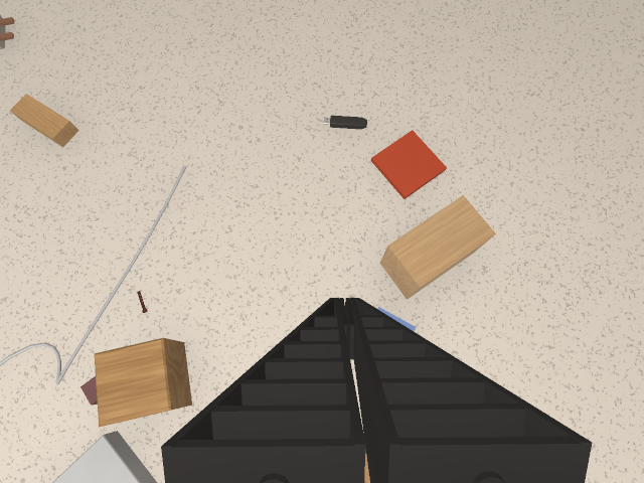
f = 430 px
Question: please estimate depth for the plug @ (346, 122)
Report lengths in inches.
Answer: 17.8 inches.

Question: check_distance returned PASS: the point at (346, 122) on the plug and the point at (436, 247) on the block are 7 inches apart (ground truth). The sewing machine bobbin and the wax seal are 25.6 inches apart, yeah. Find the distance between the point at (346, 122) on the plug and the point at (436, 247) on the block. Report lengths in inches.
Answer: 7 inches.

